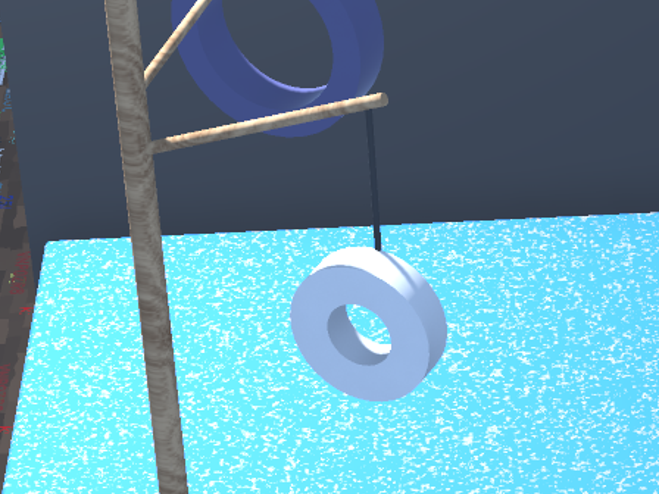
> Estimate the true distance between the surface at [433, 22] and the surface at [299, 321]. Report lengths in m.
0.51 meters
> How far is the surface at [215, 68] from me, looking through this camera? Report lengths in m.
1.72 meters
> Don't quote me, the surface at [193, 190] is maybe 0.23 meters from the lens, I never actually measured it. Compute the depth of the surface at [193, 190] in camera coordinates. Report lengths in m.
2.11 meters
